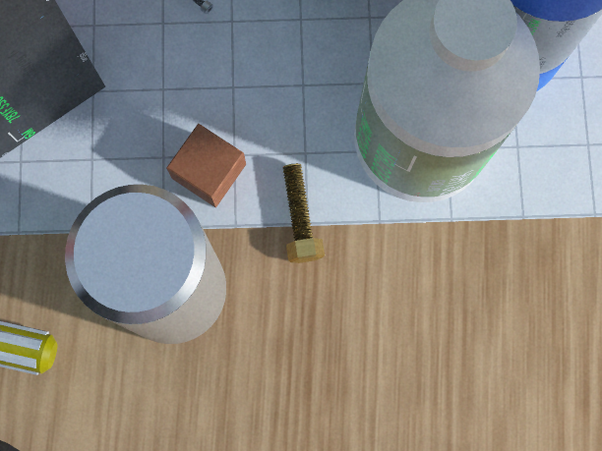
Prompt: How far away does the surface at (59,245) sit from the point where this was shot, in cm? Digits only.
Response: 54.1

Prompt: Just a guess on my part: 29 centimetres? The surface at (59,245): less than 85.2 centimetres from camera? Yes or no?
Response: yes

